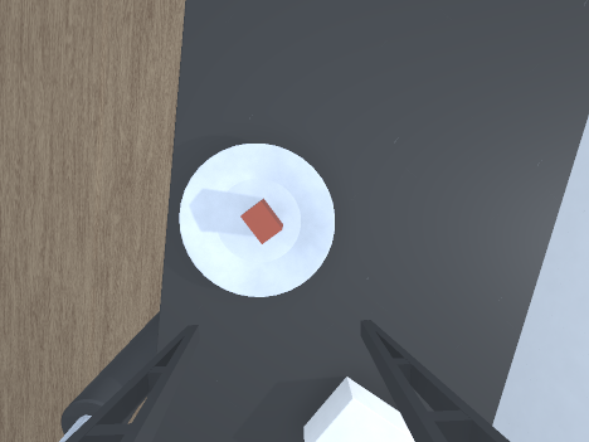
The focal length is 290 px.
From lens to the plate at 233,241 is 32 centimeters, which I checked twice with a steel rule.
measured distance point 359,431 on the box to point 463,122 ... 35 centimeters
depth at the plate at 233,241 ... 32 centimeters
